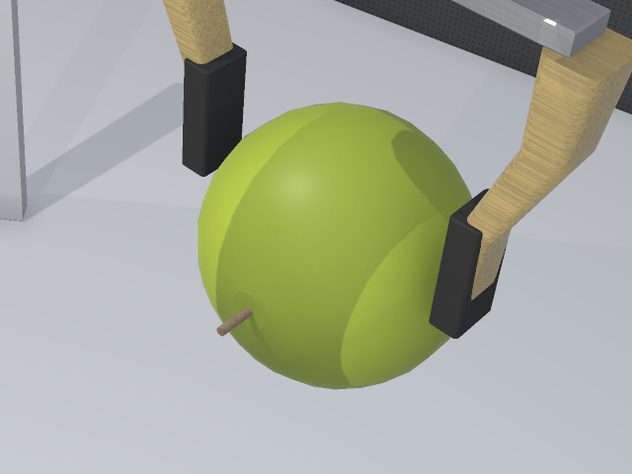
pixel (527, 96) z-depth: 2322 mm
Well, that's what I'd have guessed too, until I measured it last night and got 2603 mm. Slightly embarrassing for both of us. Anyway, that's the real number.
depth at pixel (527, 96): 2603 mm
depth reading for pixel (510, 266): 2194 mm
